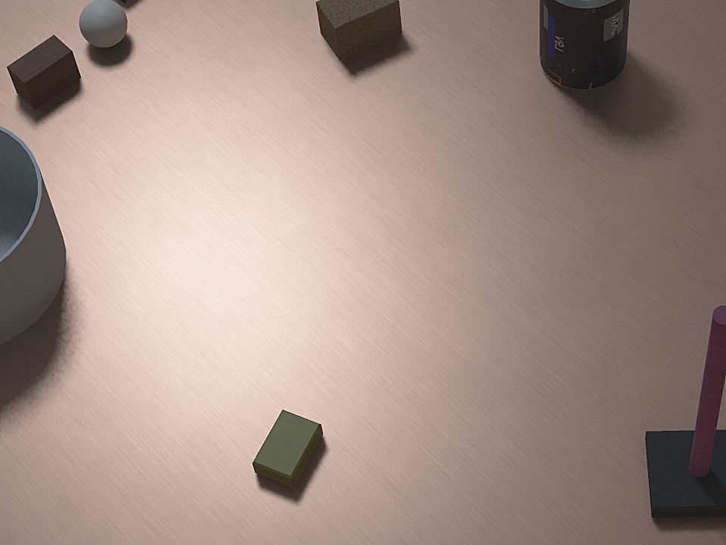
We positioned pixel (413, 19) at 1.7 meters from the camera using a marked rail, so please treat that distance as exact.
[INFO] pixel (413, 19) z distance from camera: 1.7 meters
